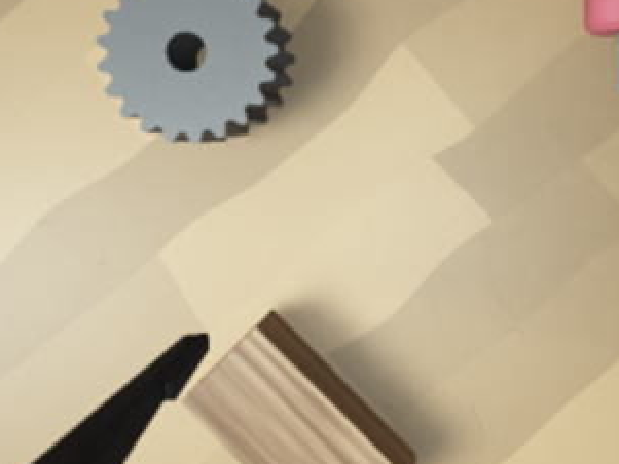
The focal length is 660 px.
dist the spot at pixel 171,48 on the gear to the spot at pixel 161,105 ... 15mm
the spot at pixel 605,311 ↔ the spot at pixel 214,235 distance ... 115mm
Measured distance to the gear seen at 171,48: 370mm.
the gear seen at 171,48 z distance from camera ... 370mm
